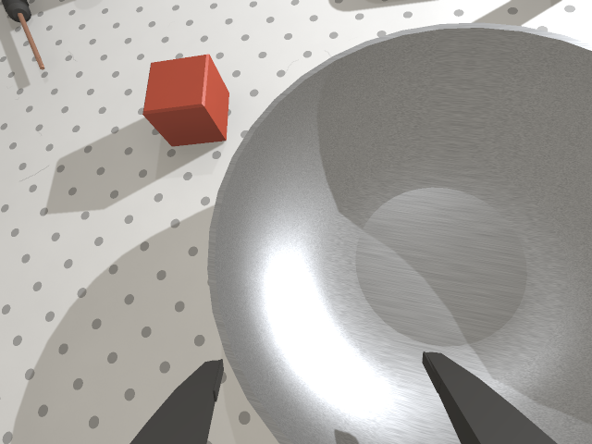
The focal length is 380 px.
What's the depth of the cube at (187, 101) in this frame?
21 cm
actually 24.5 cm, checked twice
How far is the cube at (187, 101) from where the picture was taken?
24.5 cm
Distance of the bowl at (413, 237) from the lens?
22.7 cm
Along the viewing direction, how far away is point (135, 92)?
31.5 cm
